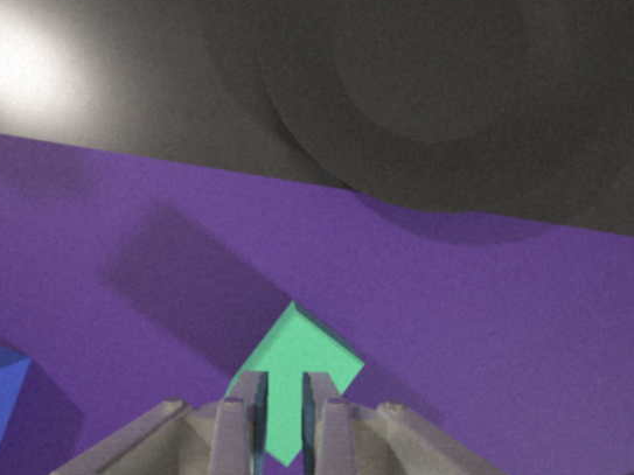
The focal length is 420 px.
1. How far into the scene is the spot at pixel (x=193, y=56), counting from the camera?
23.3 cm.
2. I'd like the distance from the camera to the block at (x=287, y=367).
17.4 cm.
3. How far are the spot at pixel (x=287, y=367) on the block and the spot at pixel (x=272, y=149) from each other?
12 cm.
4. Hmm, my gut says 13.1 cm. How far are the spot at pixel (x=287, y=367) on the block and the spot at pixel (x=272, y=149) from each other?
12 cm.
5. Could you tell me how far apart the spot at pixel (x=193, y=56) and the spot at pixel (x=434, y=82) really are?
13.6 cm.
